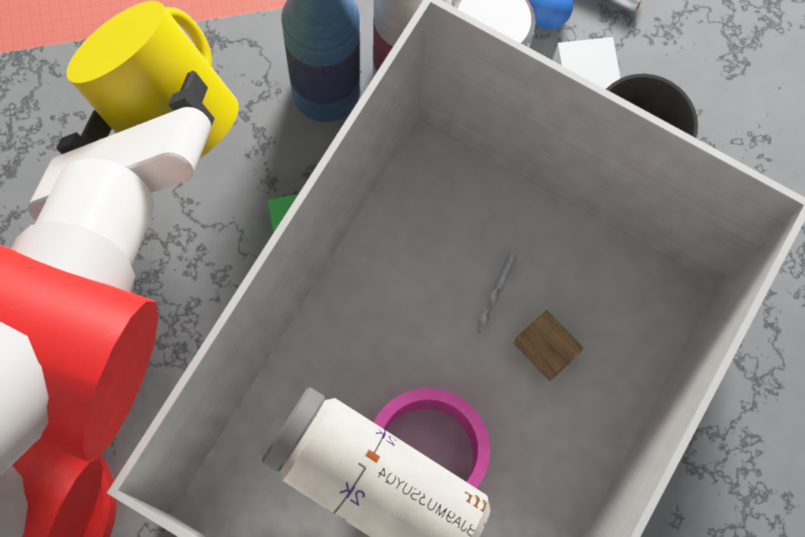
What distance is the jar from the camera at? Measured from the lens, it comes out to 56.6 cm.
The scene depth at the jar is 56.6 cm.
